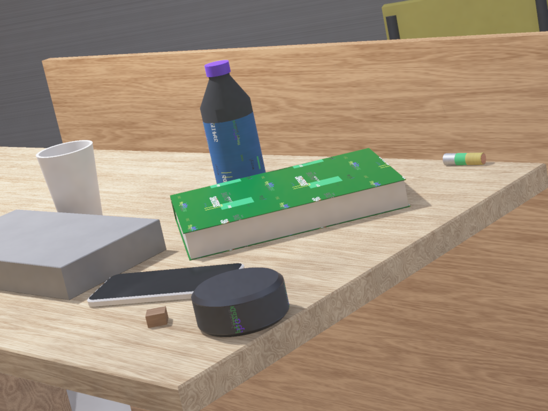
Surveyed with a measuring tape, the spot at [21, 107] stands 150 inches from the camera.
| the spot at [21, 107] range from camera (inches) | 150 |
